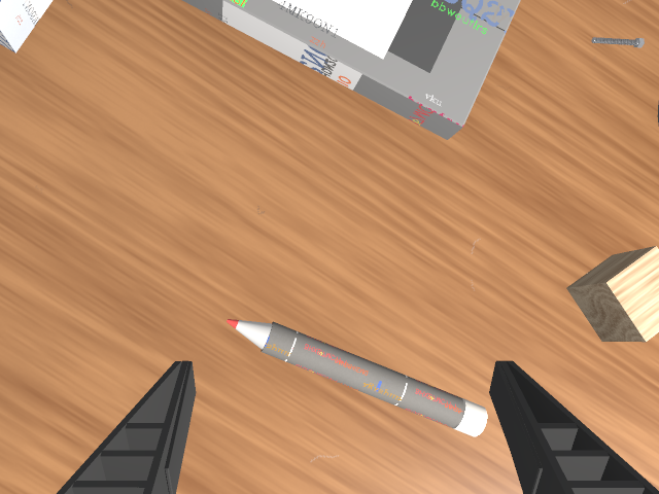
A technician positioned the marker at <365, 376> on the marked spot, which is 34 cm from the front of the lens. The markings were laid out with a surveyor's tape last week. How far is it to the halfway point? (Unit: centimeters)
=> 17 cm
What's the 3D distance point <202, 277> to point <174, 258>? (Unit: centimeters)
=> 1.9 cm
